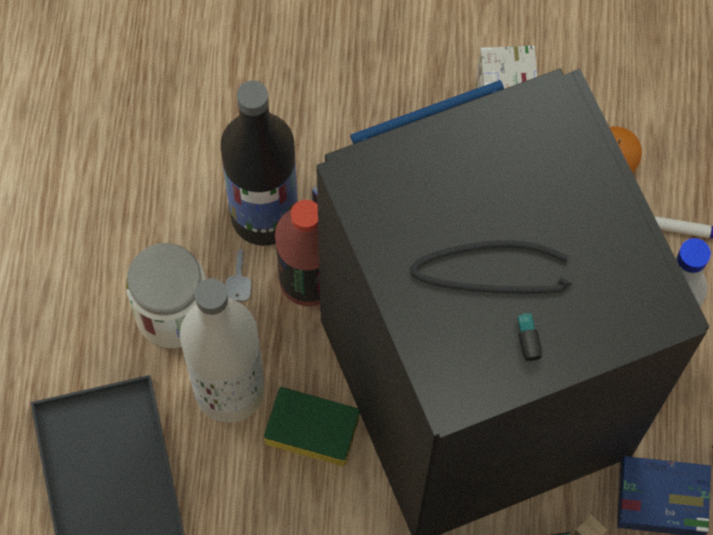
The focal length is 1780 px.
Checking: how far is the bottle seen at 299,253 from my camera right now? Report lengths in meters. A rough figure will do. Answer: 1.8 m
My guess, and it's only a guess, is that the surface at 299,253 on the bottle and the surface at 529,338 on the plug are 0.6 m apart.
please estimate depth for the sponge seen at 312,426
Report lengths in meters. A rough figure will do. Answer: 1.9 m
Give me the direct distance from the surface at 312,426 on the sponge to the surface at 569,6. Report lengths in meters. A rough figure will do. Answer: 0.6 m
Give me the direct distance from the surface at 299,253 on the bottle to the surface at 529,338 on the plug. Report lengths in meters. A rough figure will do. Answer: 0.4 m
